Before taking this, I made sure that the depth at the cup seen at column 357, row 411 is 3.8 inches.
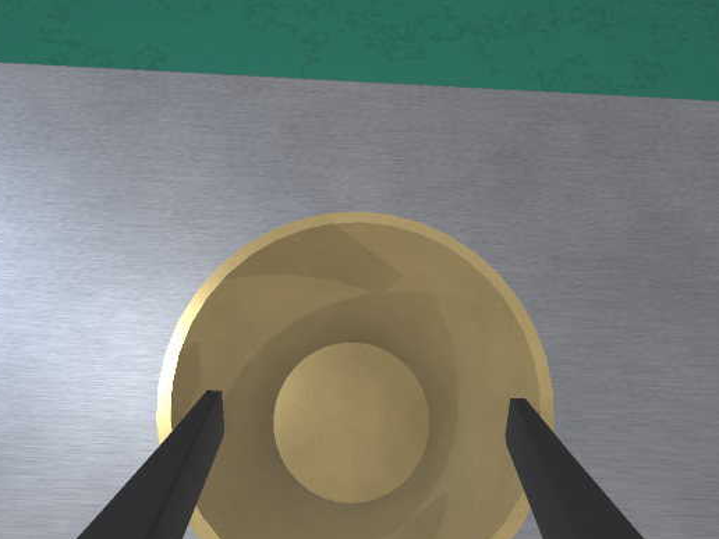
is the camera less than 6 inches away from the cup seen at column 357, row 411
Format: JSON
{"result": true}
